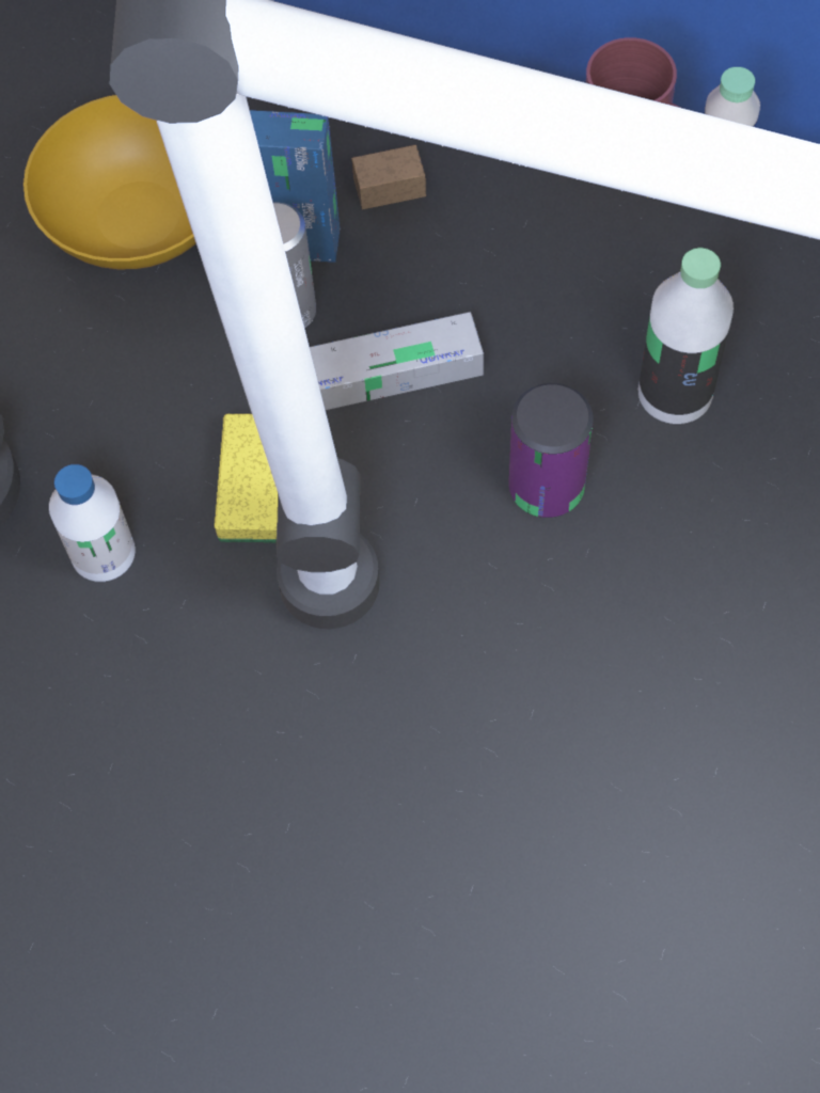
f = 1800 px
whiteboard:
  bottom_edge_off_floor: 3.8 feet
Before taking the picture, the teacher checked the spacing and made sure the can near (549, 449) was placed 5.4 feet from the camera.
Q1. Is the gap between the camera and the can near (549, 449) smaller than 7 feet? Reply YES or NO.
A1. YES

